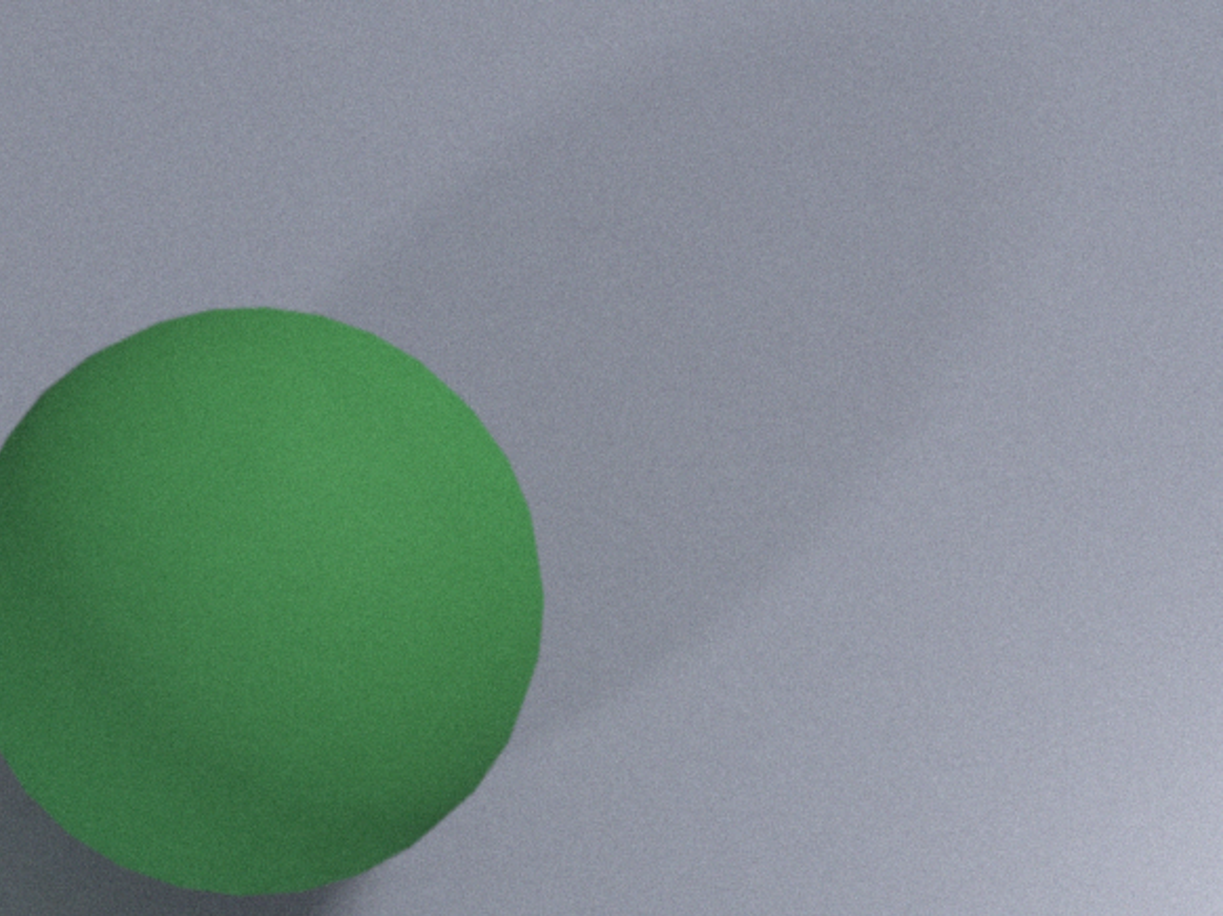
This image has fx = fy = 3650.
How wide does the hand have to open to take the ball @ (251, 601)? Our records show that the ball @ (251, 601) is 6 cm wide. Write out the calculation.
Physical size ≈ 6.0 cm (given)
There's nothing to calculate: the width is 6.0 cm.
